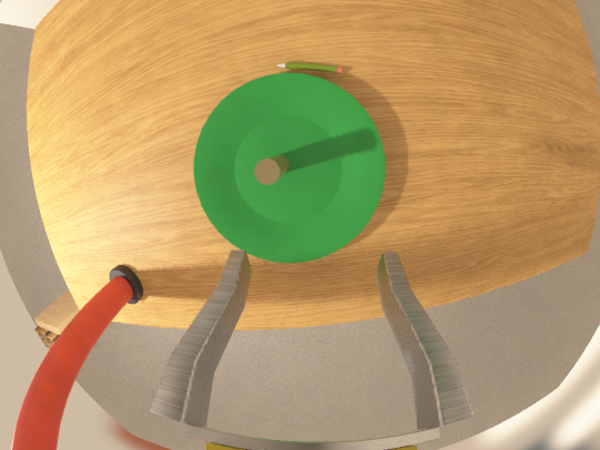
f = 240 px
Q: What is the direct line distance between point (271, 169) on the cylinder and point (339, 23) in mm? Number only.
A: 246
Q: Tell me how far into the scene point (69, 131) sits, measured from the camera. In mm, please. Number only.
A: 321
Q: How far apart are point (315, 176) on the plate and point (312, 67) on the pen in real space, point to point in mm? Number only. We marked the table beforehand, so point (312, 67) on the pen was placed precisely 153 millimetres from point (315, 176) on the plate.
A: 153
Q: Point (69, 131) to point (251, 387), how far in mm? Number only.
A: 1864
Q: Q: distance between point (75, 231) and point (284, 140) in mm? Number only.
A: 524
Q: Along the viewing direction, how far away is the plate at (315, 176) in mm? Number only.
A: 325
